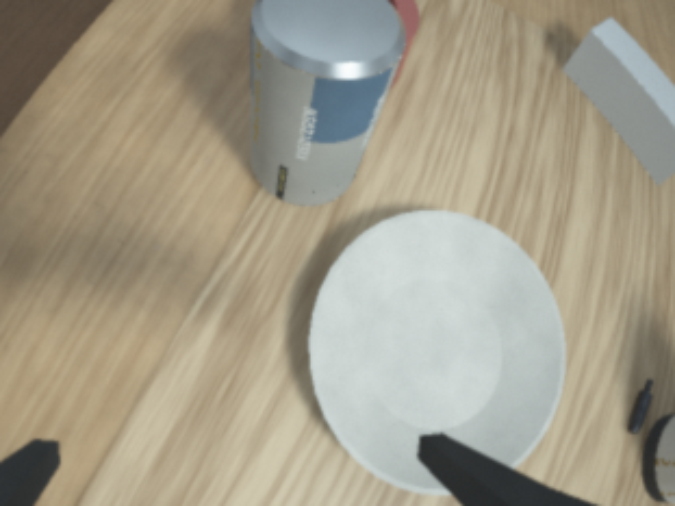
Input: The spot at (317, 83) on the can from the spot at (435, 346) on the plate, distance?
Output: 15.8 cm.
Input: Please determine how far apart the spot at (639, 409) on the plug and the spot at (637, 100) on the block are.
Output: 22.6 cm.
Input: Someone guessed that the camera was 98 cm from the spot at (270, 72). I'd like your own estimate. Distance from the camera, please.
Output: 18.8 cm.
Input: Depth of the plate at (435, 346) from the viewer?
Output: 26.9 cm.
